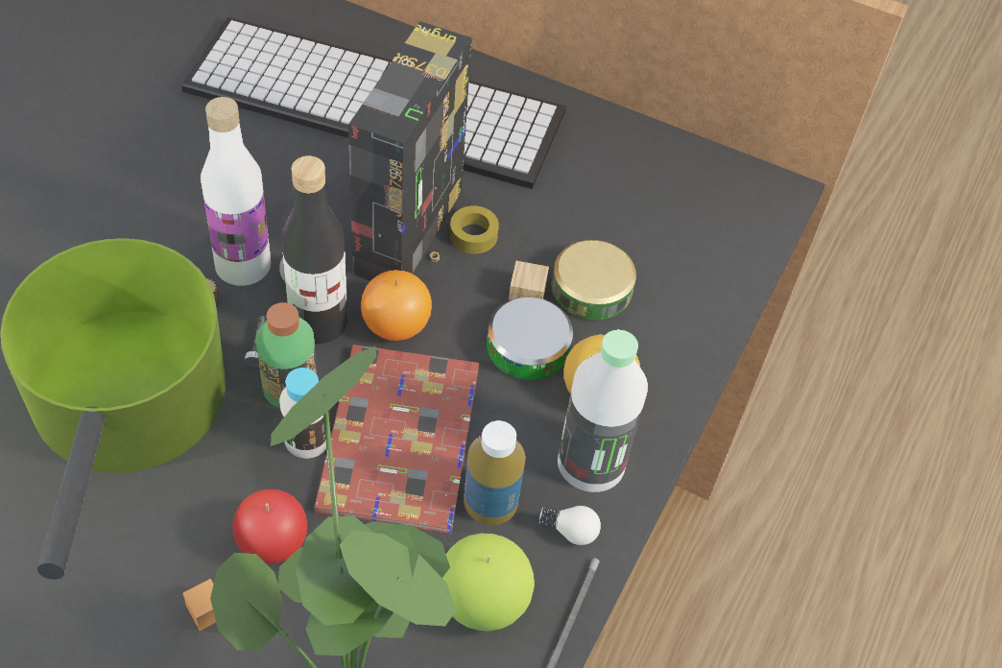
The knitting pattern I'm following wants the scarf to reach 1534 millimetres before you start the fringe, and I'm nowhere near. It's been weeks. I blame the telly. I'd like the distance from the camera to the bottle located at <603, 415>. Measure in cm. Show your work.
Physical size ≈ 6.3 cm
Edges: (569, 403), (639, 418)
Size in the image = √((639 - 569)² + (418 - 403)²) = 72 px
Focal length ≈ 1330 px
Depth = focal length × physical size / size in the image = 1330 × 6.3 / 72 = 116.4 cm
